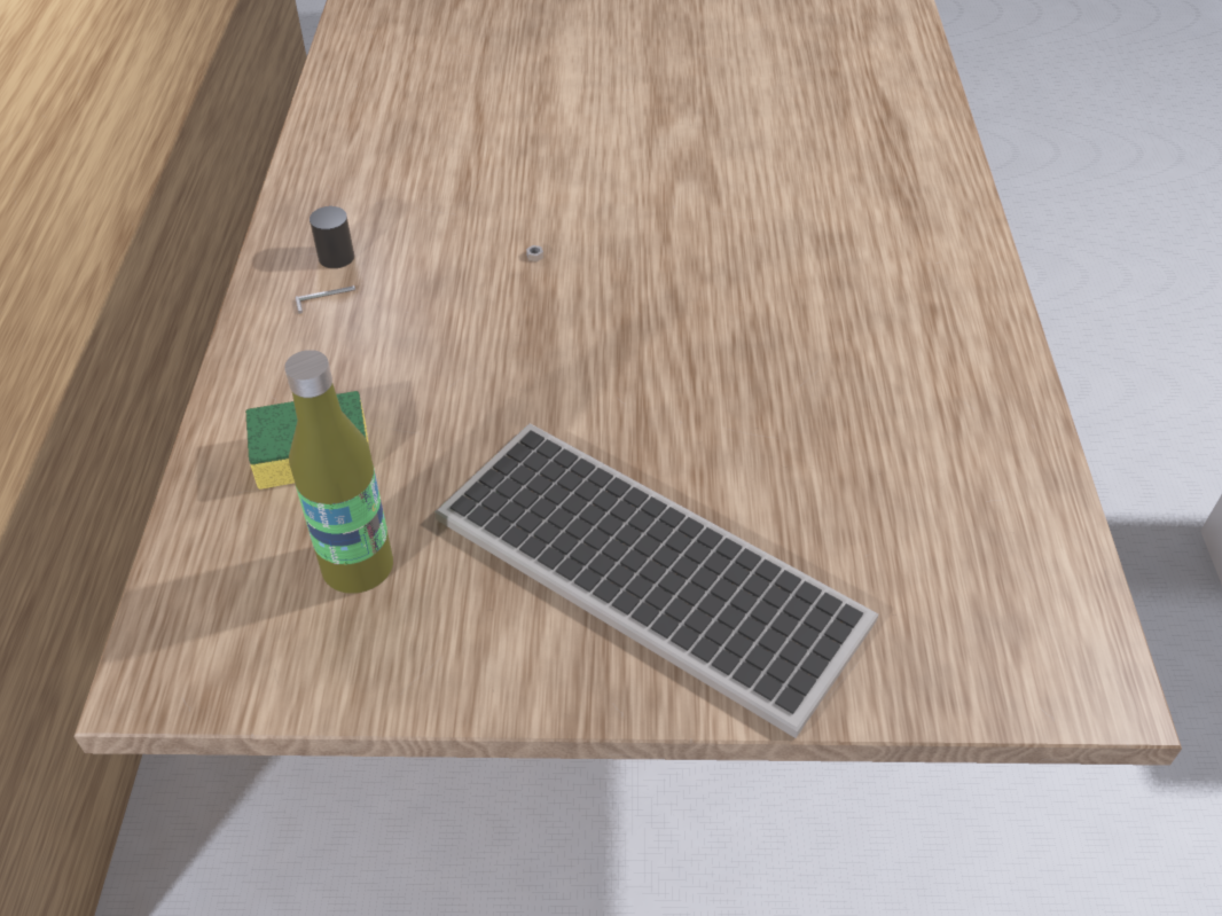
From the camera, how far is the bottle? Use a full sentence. Measured from the camera, the bottle is 89.4 cm away.
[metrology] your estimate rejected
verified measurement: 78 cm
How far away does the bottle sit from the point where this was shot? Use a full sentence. Seen from the camera, the bottle lies at a depth of 78 cm.
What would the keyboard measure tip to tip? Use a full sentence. The overall length of the keyboard works out to 31 cm.
